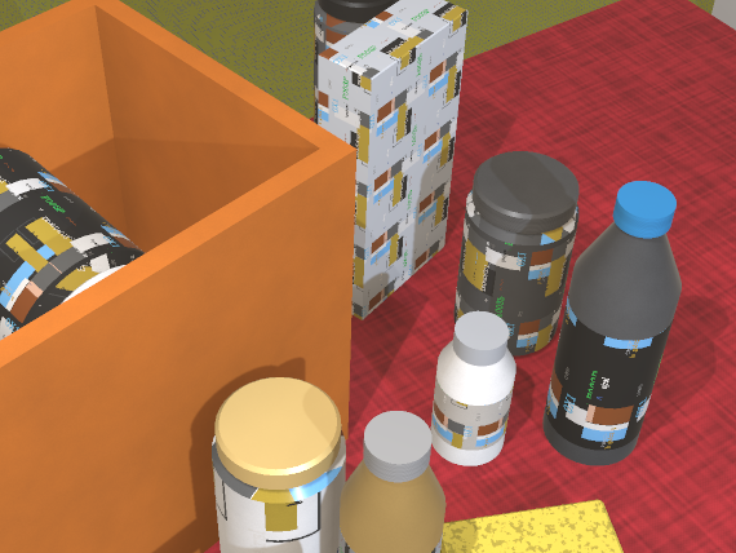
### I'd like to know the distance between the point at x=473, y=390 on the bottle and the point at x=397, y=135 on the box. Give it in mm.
Approximately 161 mm.

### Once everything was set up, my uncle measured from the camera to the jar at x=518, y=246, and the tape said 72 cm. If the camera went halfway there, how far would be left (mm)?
That would be 360 mm.

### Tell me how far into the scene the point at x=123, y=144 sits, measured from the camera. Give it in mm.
That's 731 mm.

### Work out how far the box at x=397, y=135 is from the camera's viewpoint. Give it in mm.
733 mm from the camera.

